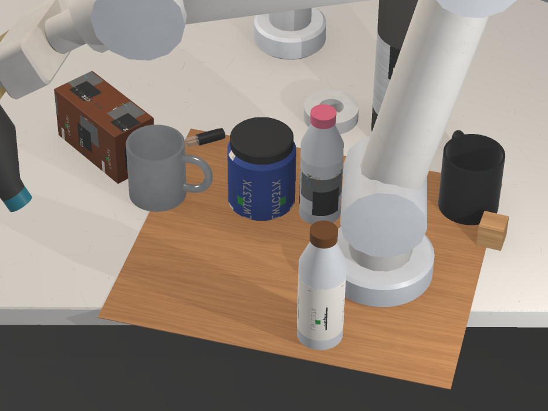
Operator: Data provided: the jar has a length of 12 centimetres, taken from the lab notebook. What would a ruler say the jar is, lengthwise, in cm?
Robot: 12
